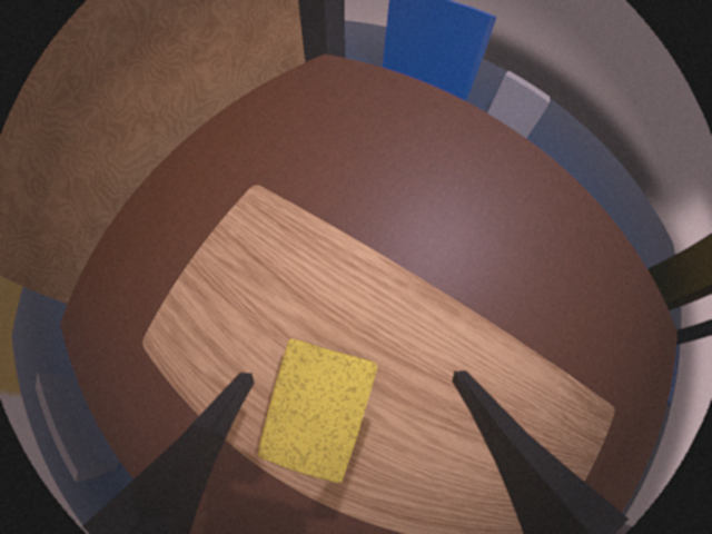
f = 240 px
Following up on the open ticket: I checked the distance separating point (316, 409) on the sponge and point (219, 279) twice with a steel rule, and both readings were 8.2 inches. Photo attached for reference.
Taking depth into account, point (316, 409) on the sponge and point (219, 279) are 8.2 inches apart.
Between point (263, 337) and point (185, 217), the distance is 9.8 inches.
